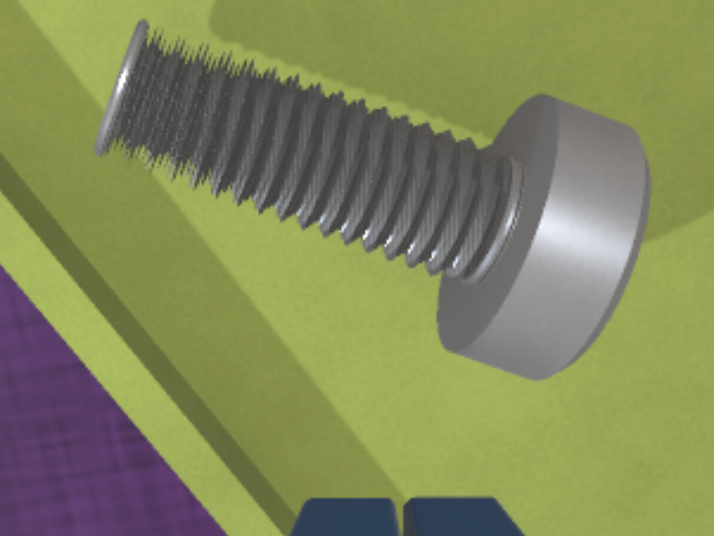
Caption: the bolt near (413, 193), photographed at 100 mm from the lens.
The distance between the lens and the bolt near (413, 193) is 100 mm.
